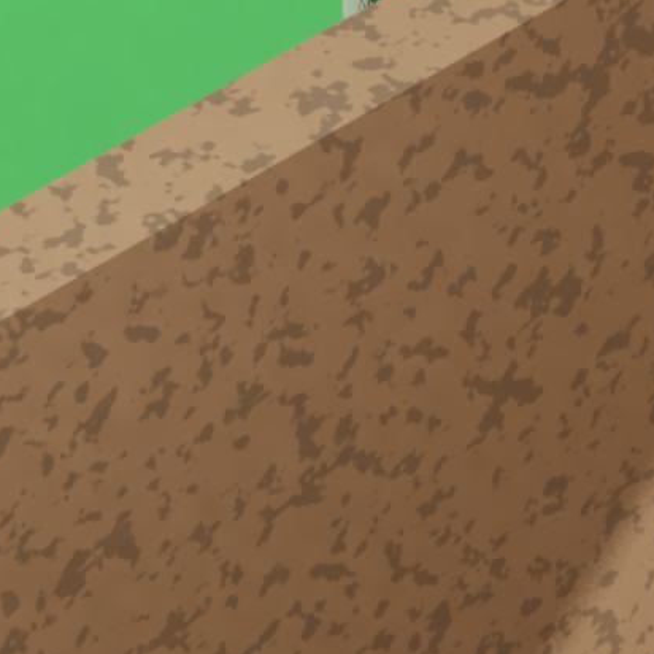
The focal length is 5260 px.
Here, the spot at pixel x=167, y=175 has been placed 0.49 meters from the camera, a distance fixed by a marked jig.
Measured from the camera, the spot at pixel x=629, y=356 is 0.545 meters away.
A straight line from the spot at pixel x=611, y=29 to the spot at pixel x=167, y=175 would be 0.052 meters long.
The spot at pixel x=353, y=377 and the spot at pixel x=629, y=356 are 0.042 meters apart.
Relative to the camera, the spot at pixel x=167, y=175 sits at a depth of 0.49 meters.
